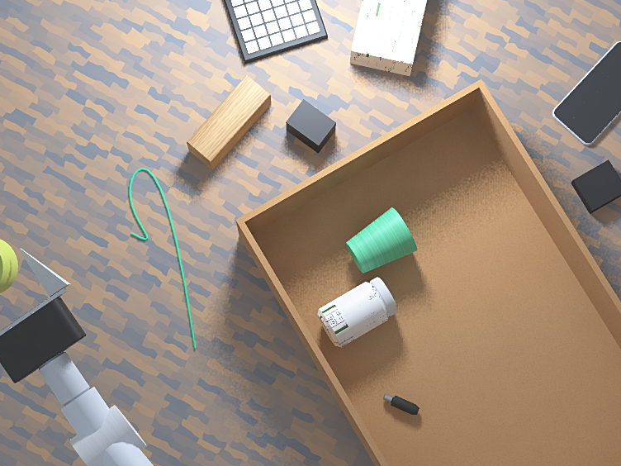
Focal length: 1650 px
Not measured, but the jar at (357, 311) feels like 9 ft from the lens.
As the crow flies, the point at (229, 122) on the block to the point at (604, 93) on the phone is 2 ft.
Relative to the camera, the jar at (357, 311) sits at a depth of 8 ft.
